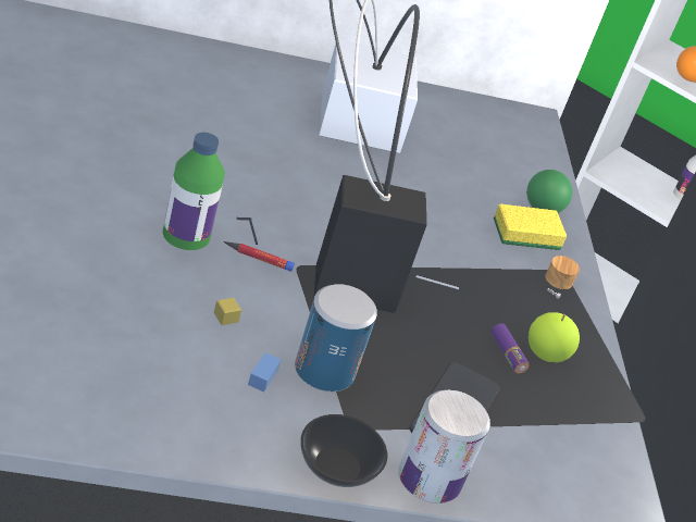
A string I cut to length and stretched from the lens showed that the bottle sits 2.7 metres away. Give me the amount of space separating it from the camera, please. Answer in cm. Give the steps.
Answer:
Depth = 270.0 cm (as stated)
So the depth is 270.0 cm.
